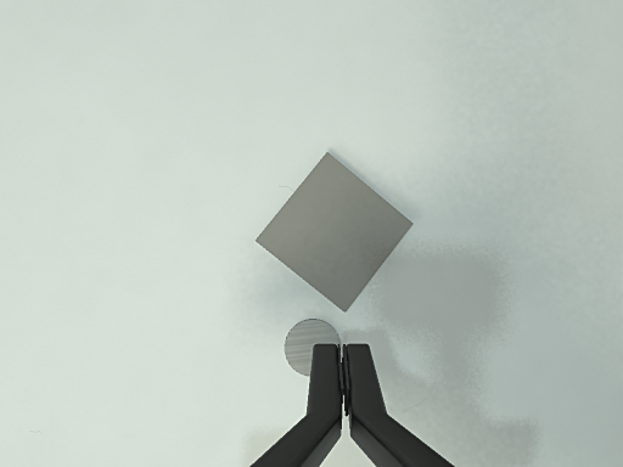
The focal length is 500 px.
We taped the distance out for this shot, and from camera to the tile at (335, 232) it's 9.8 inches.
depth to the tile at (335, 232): 9.8 inches
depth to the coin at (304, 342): 9.7 inches
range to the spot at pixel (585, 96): 11 inches
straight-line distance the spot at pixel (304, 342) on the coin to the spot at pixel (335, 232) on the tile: 2.2 inches
